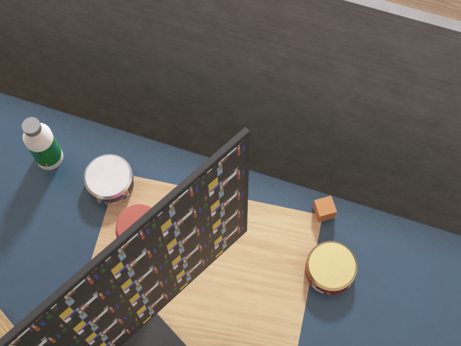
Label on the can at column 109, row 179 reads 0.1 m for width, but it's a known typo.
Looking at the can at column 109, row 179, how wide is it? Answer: Approx. 0.08 m
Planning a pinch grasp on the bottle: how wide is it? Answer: Approx. 0.05 m
